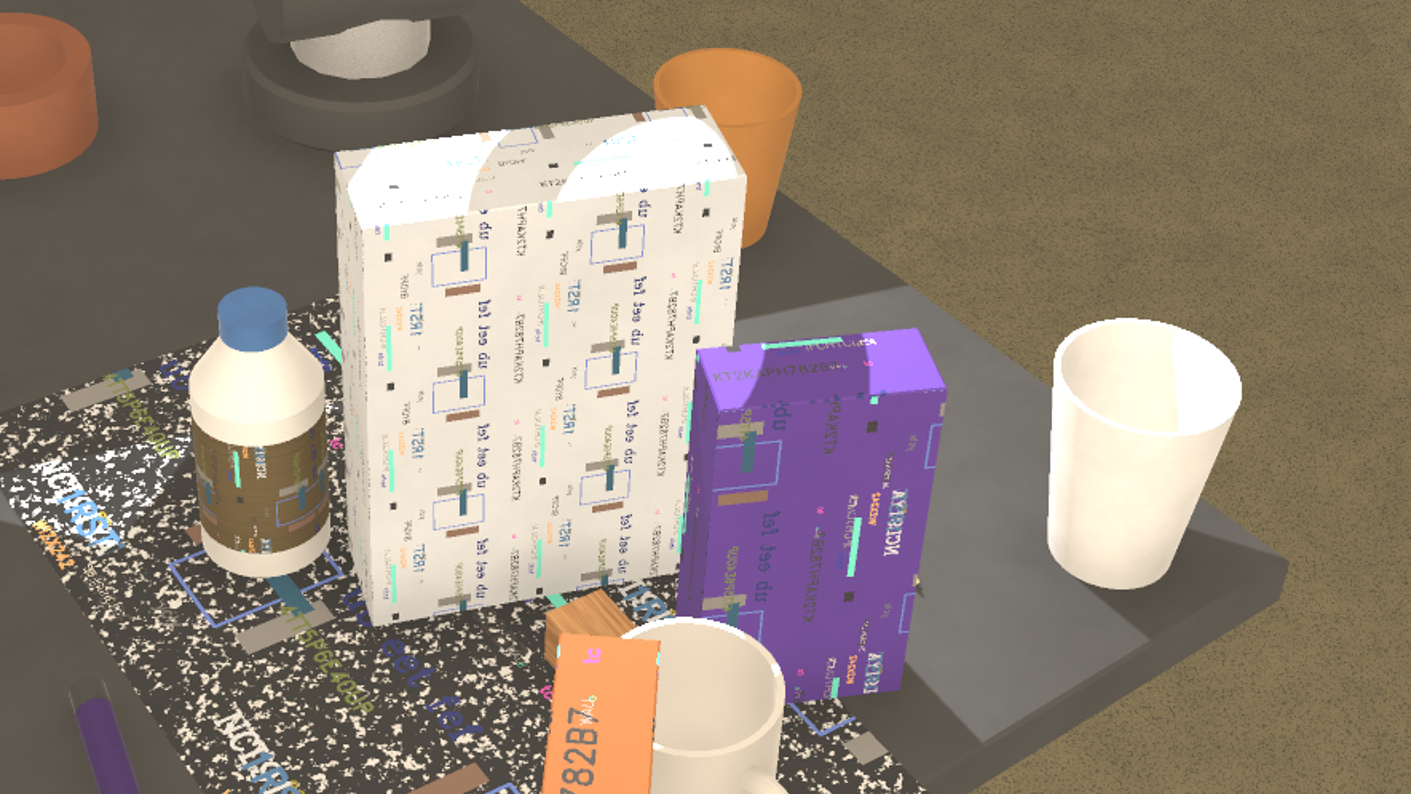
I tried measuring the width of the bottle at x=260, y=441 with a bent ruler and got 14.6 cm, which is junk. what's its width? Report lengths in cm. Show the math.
Distance ≈ 107.0 cm
Endpoints: (194, 437), (326, 427)
Span in the image = √((326 − 194)² + (437 − 427)²) = 132 px
Focal length ≈ 2400 px
Real span = distance × span in the image ÷ focal length = 107.0 × 132 ÷ 2400 = 5.9 cm
